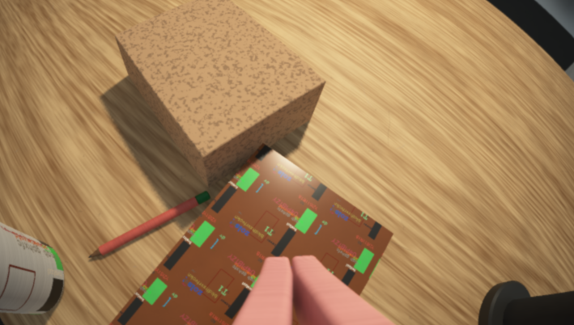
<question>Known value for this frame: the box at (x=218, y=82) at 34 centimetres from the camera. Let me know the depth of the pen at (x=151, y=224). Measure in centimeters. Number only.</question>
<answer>32.9</answer>
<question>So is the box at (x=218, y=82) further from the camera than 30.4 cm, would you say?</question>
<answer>yep</answer>
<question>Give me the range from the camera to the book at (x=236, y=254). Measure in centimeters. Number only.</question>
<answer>31.5</answer>
